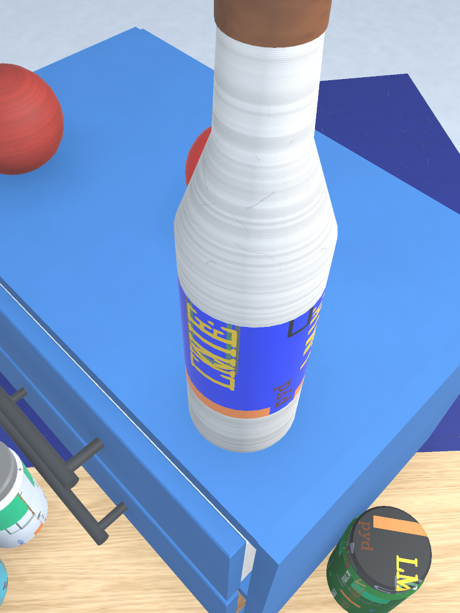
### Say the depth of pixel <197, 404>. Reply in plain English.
Relative to the camera, pixel <197, 404> sits at a depth of 286 millimetres.

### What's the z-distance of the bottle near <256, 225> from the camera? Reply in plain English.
The camera is separated from the bottle near <256, 225> by 182 millimetres.

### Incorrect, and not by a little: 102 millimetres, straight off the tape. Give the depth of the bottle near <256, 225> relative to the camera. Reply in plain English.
The distance between the lens and the bottle near <256, 225> is 102 millimetres.

